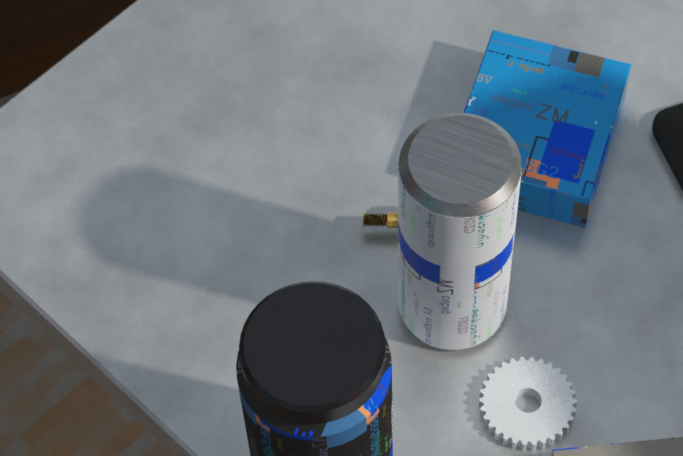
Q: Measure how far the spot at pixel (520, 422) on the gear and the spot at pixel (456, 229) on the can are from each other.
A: 4.9 in.
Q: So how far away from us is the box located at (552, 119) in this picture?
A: 36 in.
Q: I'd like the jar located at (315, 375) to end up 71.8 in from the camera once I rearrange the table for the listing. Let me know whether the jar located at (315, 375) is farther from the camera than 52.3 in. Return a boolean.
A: False
